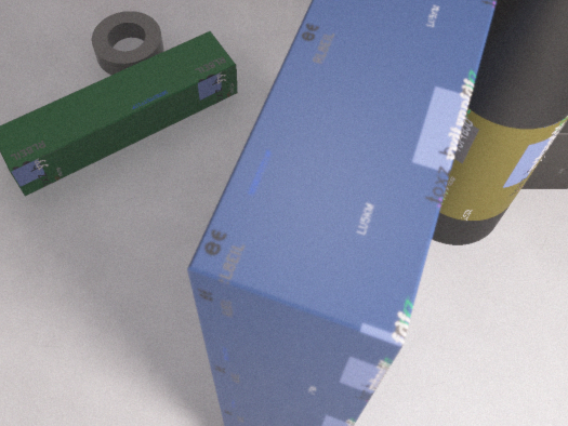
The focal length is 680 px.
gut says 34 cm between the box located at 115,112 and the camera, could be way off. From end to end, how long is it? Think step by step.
Depth ≈ 51.3 cm
Edges: (5, 164), (228, 55)
Apparent size = √((228 − 5)² + (164 − 55)²) = 248 px
Actual size = depth × apparent size / focal length = 51.3 × 248 / 680 = 18.7 cm
